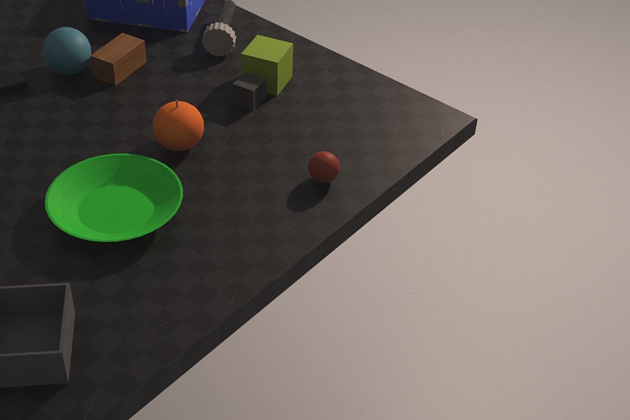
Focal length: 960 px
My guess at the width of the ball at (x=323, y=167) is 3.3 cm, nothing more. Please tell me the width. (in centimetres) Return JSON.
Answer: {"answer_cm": 3.9}
